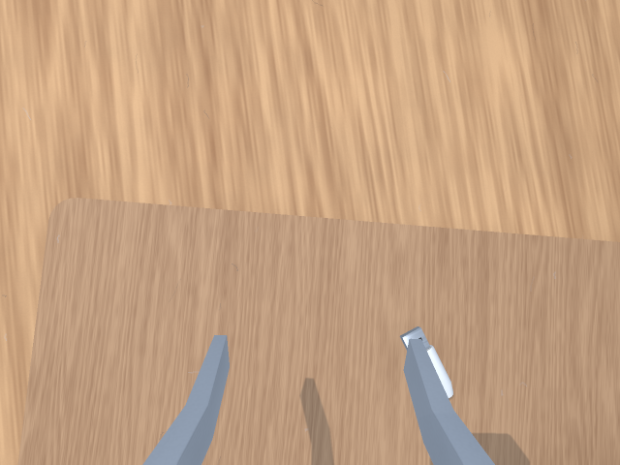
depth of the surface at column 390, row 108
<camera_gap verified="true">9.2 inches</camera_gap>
9.2 inches
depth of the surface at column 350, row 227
about 8.9 inches
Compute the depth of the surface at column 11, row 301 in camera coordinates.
about 8.2 inches
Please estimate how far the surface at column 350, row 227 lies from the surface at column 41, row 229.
about 6.5 inches
